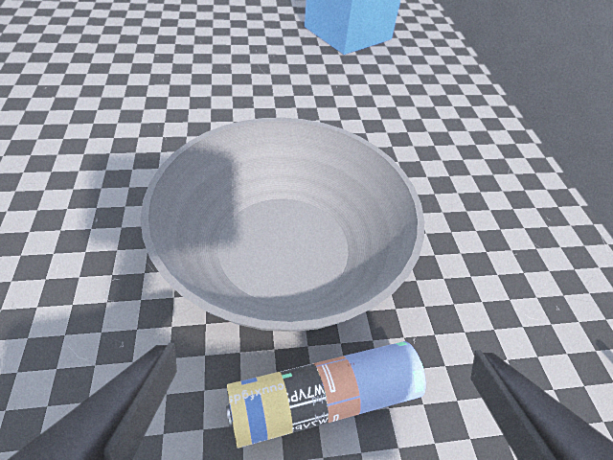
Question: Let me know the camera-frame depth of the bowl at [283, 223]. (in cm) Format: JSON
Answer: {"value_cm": 21.3}

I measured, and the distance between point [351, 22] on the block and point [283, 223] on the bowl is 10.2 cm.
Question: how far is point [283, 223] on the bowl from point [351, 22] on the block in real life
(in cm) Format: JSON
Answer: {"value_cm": 10.2}

